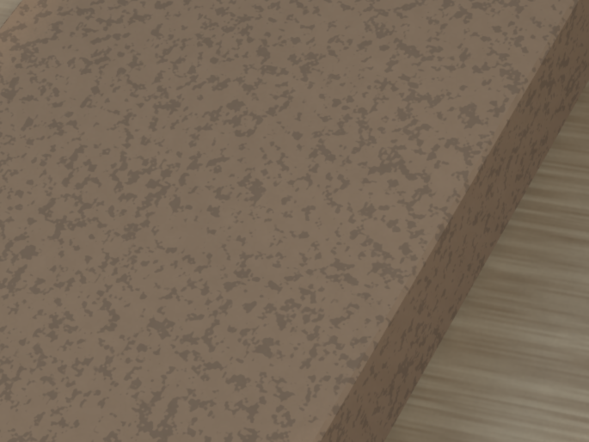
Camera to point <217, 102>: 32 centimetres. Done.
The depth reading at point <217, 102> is 32 centimetres.
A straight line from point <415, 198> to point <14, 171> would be 7.1 centimetres long.
